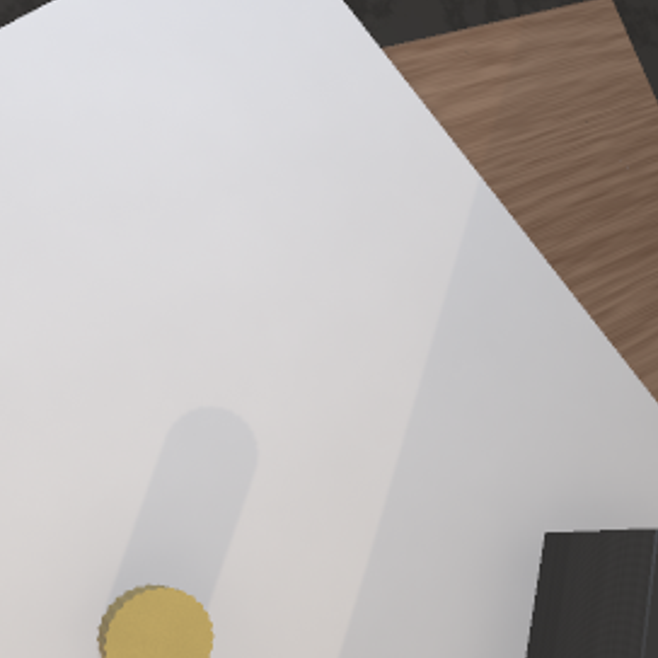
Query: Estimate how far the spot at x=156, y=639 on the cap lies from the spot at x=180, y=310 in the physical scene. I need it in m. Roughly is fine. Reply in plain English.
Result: Roughly 0.12 m in a straight line.
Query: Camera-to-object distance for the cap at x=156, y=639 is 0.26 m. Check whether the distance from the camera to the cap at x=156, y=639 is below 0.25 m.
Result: no
